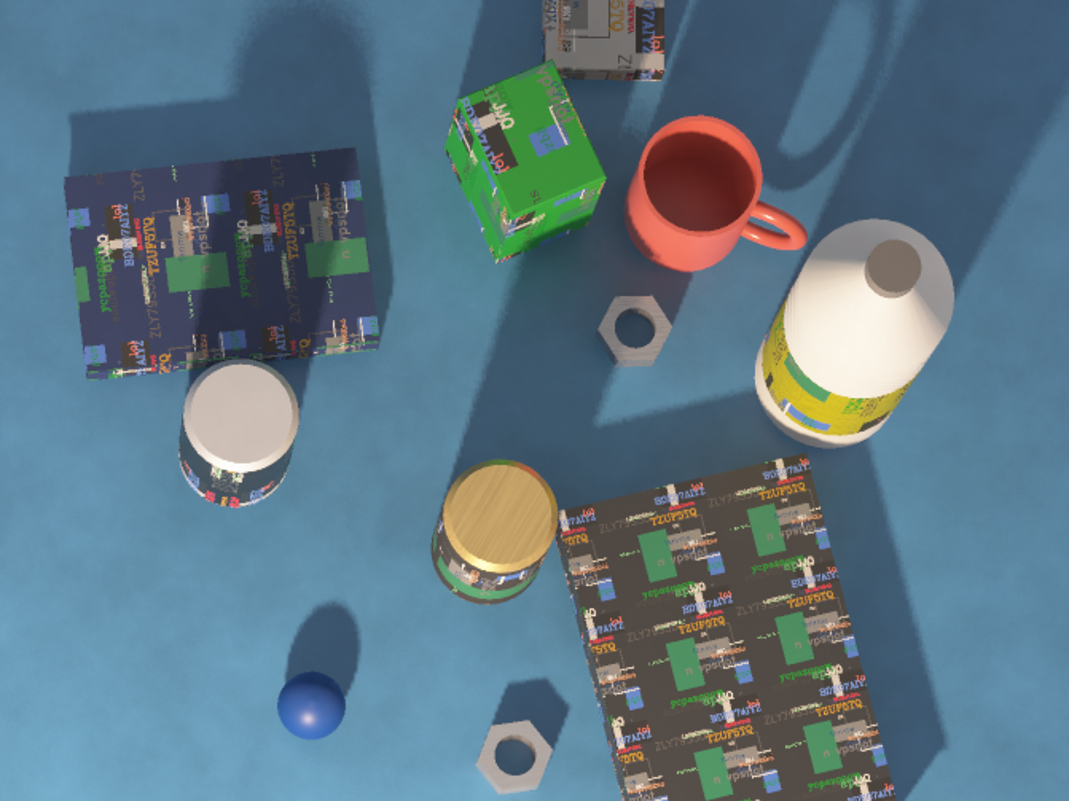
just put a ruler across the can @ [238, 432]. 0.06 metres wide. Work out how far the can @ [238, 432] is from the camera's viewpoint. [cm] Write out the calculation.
Real size ~ 6.0 cm (given)
Endpoints: (182, 423), (294, 442)
Size in pixels = sqrt((294 - 182)**2 + (442 - 423)**2) = 114 px
Focal length ~ 6910 px
Depth = focal length * real size / size in pixels = 6910 * 6.0 / 114 = 363.7 cm
